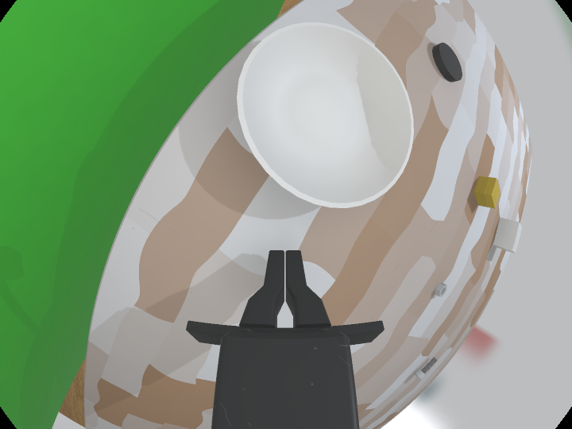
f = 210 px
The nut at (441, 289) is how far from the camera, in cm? 20.8
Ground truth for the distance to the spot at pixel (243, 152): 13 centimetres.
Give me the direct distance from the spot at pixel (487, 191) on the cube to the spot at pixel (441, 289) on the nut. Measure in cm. 14.2
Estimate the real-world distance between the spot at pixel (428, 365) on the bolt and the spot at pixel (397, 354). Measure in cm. 13.2
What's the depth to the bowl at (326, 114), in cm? 13.5
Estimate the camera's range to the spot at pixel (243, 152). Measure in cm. 13
